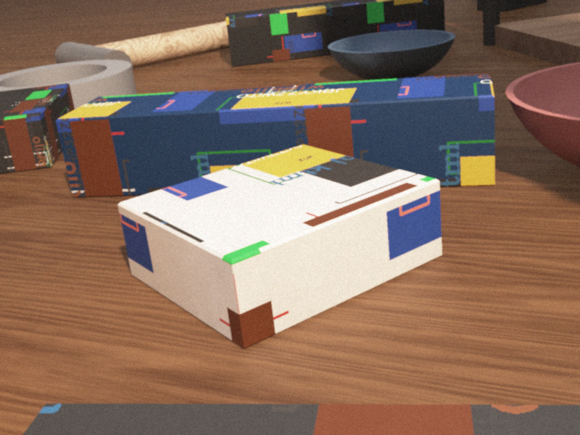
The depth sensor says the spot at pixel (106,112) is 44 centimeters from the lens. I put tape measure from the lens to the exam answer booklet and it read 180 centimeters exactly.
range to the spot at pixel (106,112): 44 centimeters.
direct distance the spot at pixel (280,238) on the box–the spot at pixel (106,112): 20.9 centimeters.
